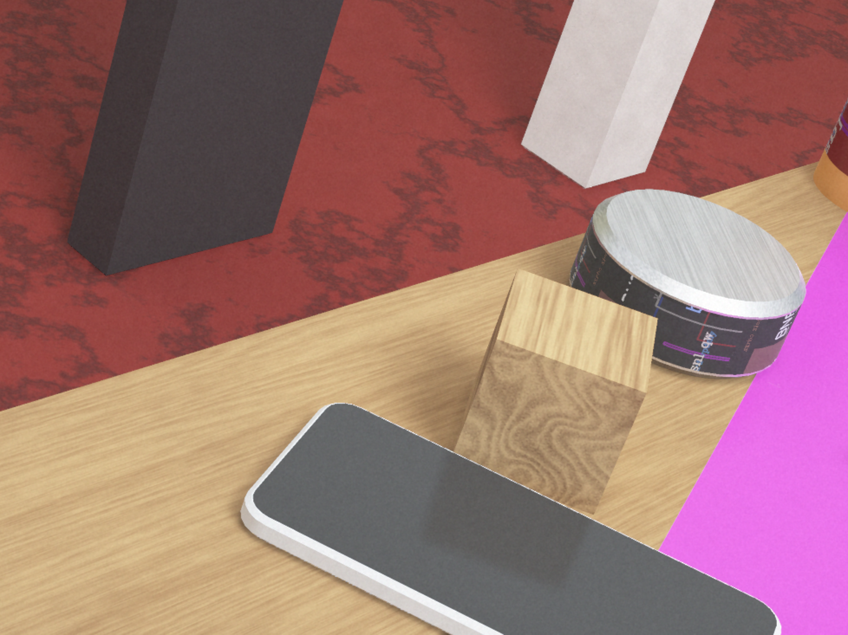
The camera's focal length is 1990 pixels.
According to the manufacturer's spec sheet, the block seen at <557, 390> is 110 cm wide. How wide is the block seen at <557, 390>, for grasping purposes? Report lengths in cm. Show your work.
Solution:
110 cm can't be right, so I'll go by the picture.
Distance from the camera ≈ 62.2 cm
Endpoints: (481, 362), (634, 420)
Apparent size = √((634 − 481)² + (420 − 362)²) = 164 px
Physical size = distance from the camera × apparent size / focal length = 62.2 × 164 / 1990 = 5.1 cm
